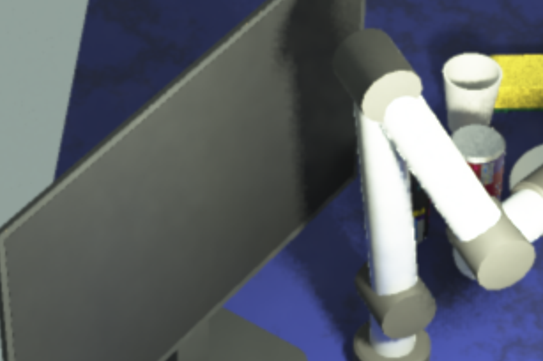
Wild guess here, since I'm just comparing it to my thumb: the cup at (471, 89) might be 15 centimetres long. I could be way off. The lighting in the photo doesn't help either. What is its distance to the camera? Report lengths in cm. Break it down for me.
Actual span: about 9.0 cm
Edge pixels: (473, 53), (473, 124)
Span in pixels = 124 - 53 = 71 px
Focal length: about 2570 px
Distance = focal length * actual span / span in pixels = 2570 * 9.0 / 71 = 325.8 cm
